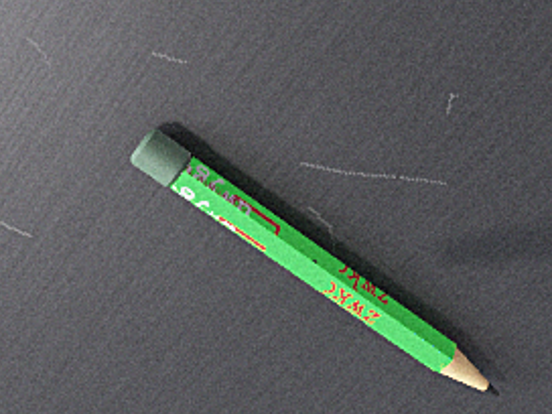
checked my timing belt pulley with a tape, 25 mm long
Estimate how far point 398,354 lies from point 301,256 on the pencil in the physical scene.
42 mm
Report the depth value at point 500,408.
197 mm
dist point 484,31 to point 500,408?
100 mm
